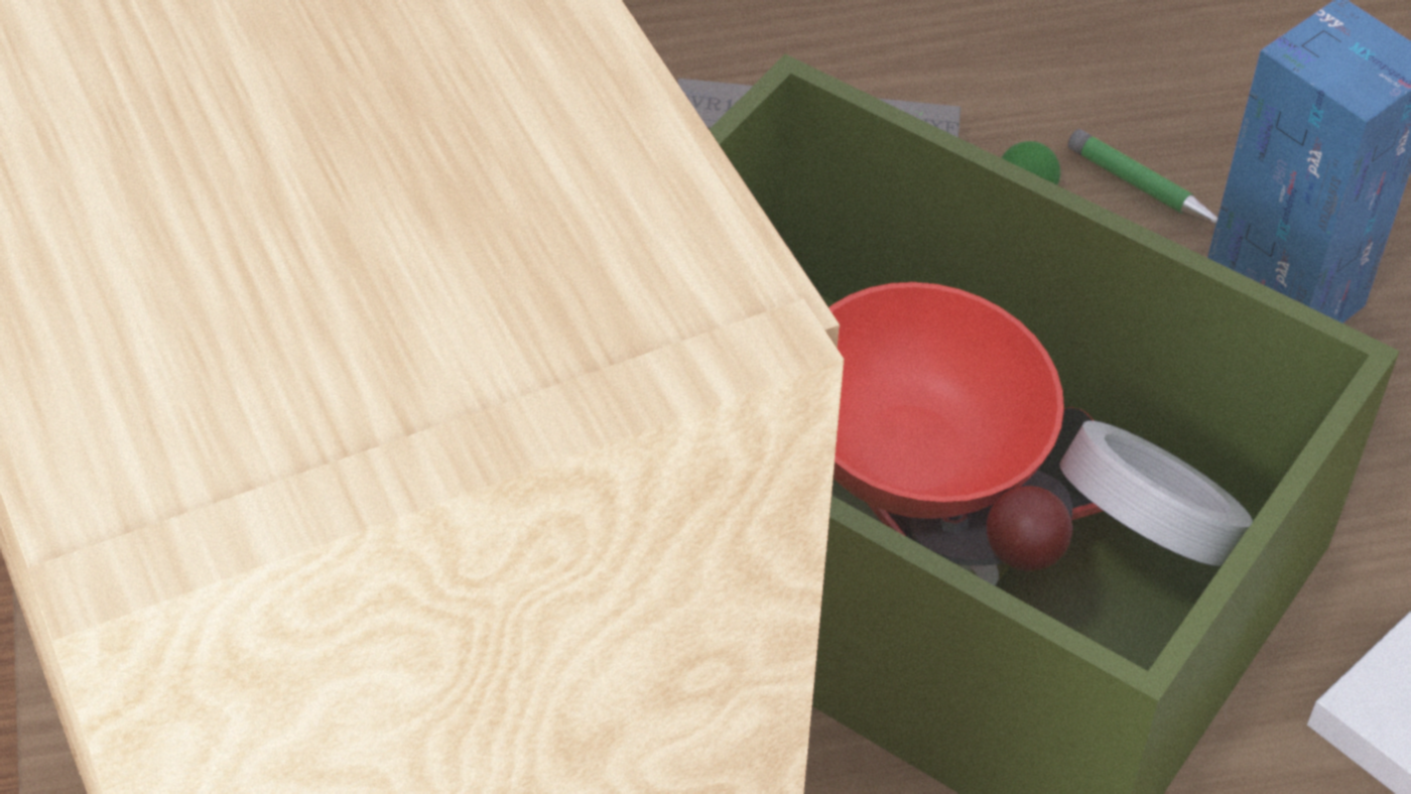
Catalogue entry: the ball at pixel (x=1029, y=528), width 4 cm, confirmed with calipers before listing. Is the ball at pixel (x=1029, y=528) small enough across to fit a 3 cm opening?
no
